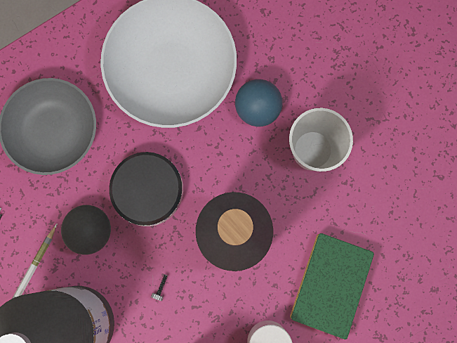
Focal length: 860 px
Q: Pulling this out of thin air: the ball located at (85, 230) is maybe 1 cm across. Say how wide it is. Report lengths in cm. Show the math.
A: Distance from the camera ≈ 97.6 cm
Opposite edges: (61, 229), (110, 229)
Apparent size = 110 − 61 = 49 px
True size = distance from the camera × apparent size ÷ focal length = 97.6 × 49 ÷ 860 = 5.6 cm
